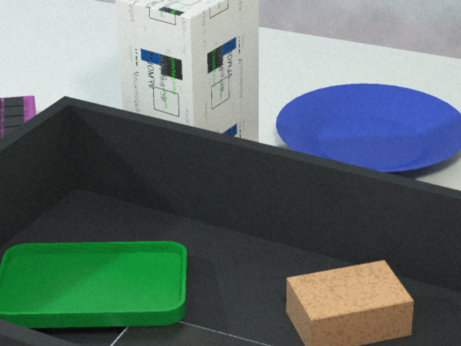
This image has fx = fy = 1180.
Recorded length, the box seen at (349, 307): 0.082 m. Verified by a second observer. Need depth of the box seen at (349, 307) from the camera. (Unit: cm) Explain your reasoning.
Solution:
True span ≈ 8.2 cm (from the question)
Edges: (290, 318), (408, 294)
Span in pixels = √((408 - 290)² + (318 - 294)²) = 120 px
Depth = focal length × true span / span in pixels = 1180 × 8.2 / 120 = 80.6 cm
